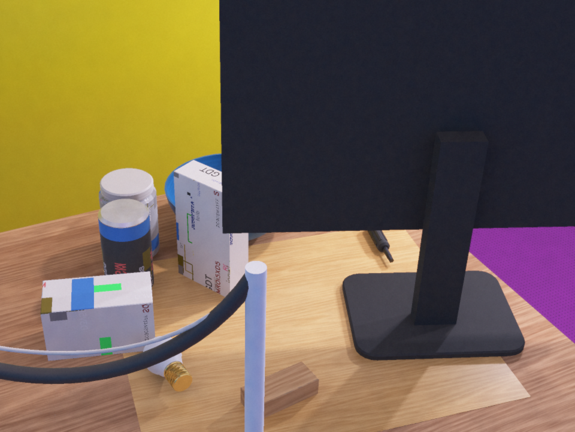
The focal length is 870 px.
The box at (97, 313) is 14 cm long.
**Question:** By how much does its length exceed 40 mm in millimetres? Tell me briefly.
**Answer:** Going by the figure you gave, it's 100 mm.

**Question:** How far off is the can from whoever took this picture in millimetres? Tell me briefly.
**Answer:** That's 1190 mm.

